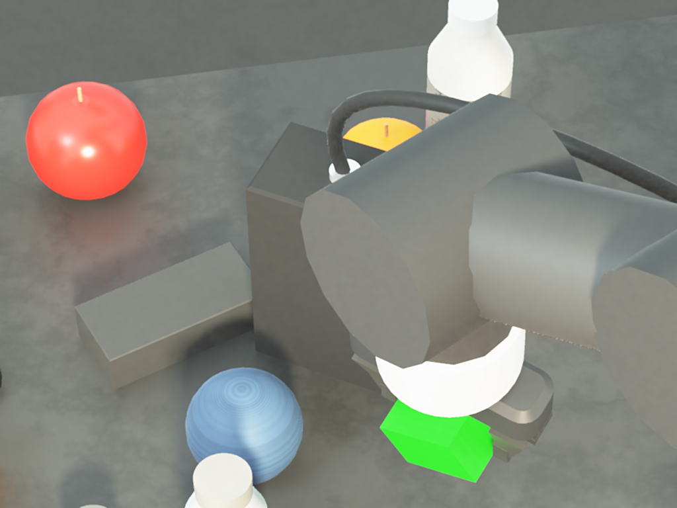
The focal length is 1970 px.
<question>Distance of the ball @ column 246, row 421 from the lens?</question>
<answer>42.7 inches</answer>
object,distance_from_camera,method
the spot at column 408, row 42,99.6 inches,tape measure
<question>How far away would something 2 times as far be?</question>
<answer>199.2 inches</answer>
